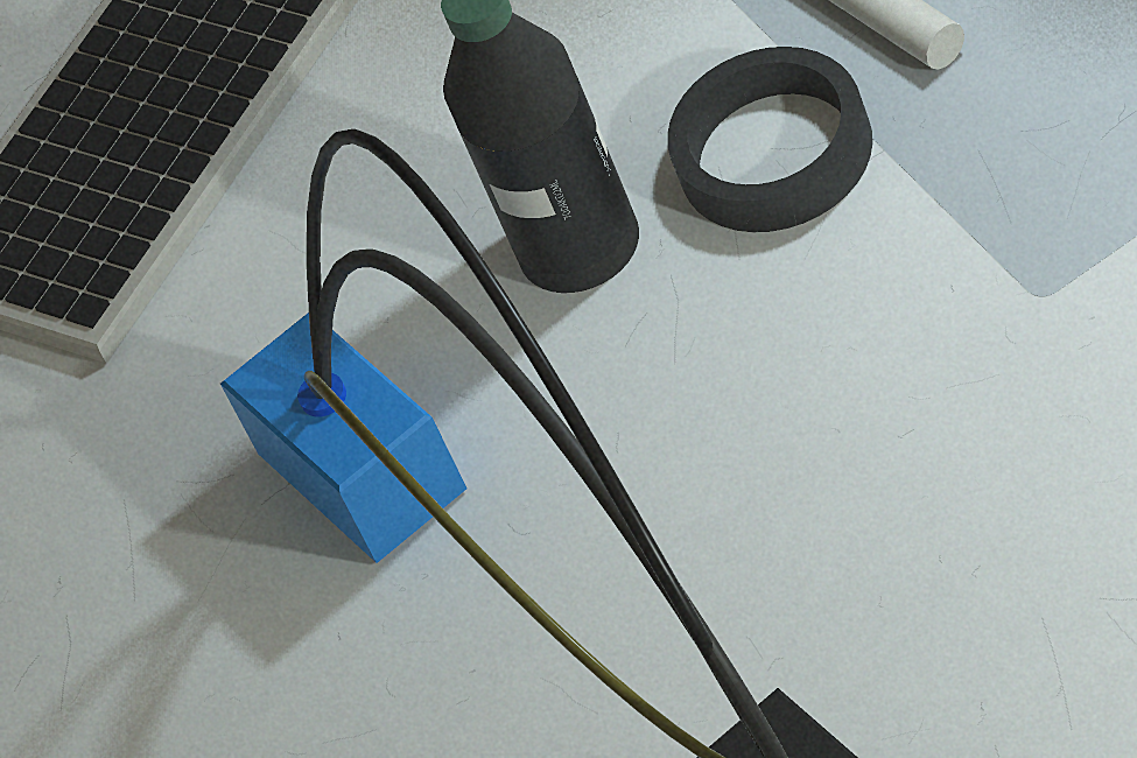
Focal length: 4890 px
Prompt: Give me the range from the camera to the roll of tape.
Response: 2.31 m.

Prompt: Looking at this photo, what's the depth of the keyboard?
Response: 2.47 m.

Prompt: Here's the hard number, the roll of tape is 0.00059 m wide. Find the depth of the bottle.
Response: 2.26 m.

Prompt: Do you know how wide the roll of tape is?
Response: That 0.00059 m doesn't fit this picture. I'd estimate 0.1 m.

